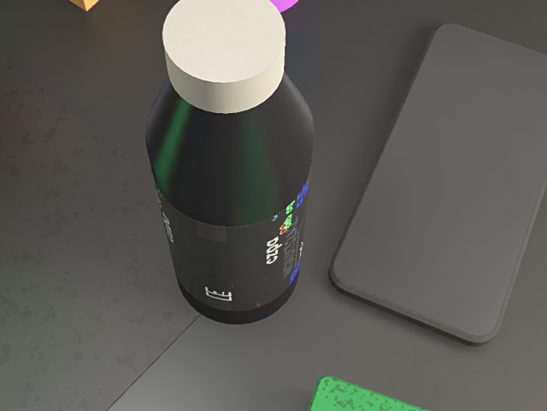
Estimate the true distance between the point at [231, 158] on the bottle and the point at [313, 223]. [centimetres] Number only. 12.5
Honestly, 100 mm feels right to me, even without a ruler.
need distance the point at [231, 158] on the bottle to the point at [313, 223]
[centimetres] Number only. 12.5
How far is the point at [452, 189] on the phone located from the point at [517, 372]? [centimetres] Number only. 7.6
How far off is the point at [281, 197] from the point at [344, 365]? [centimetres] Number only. 10.1
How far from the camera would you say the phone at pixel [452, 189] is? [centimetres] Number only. 34
